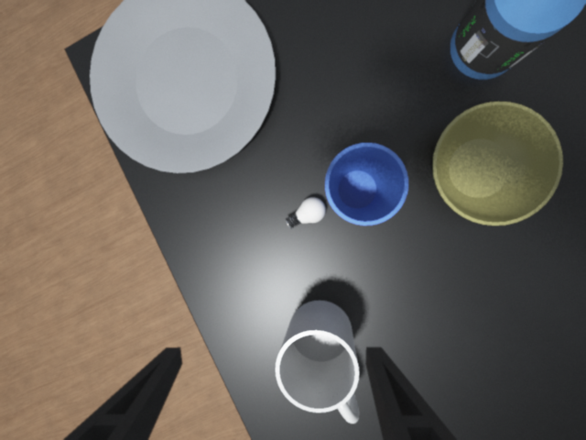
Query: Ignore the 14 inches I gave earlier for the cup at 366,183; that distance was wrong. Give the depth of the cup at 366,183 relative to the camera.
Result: 15.2 inches.
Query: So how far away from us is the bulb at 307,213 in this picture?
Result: 14.6 inches.
